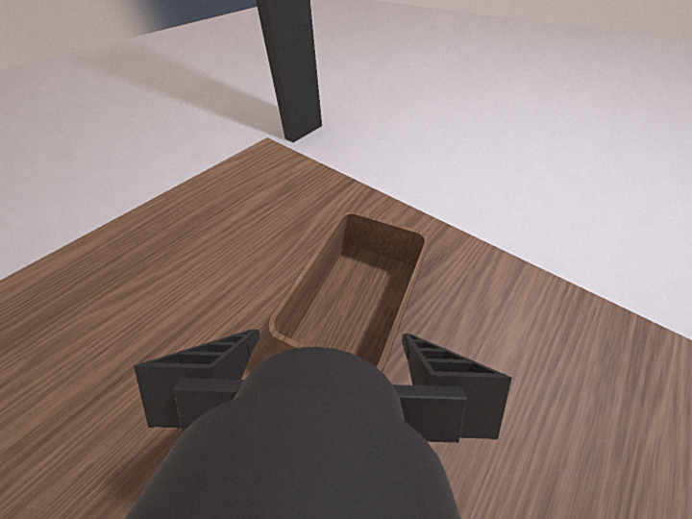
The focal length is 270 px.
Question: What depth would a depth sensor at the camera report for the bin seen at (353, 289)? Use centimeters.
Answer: ~29.3 cm.

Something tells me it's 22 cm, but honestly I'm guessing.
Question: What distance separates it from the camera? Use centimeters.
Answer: ~29.3 cm.

